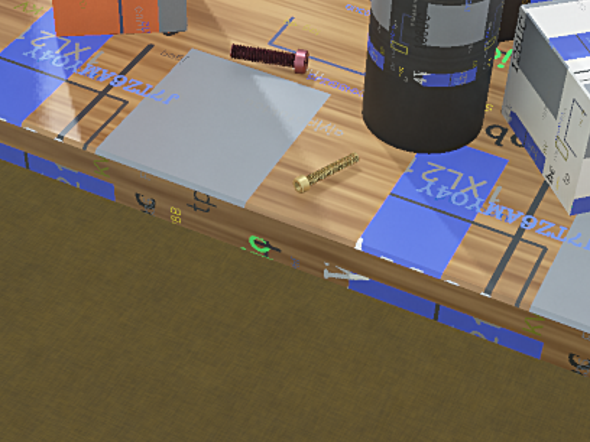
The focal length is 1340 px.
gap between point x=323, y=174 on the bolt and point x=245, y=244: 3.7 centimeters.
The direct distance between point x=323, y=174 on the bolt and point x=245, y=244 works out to 3.7 centimeters.
